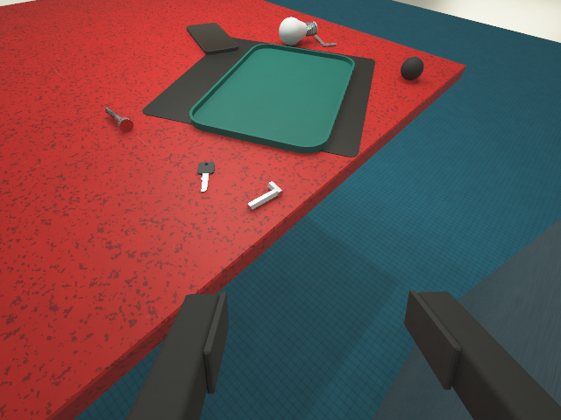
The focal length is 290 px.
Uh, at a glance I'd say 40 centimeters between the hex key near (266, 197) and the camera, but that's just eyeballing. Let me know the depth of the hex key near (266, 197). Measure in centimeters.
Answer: 32
